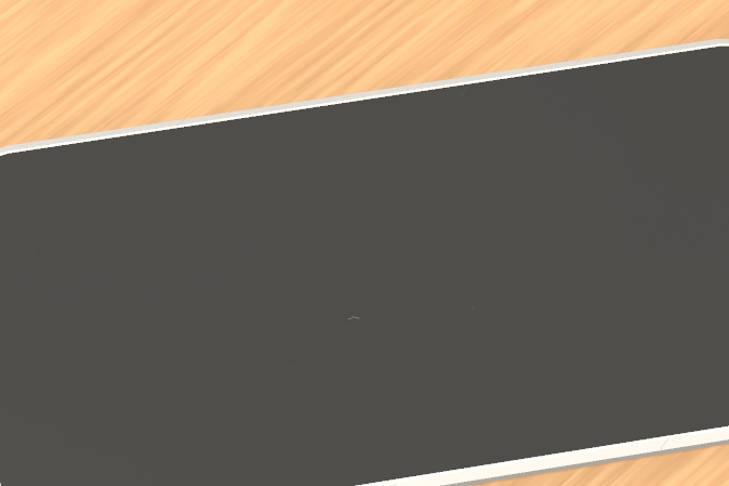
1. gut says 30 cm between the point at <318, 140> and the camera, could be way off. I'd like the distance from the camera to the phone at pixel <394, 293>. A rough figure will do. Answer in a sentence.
The phone at pixel <394, 293> is at a depth of 33 cm.
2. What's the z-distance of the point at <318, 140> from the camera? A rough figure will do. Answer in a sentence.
The point at <318, 140> sits 34 cm from the camera.
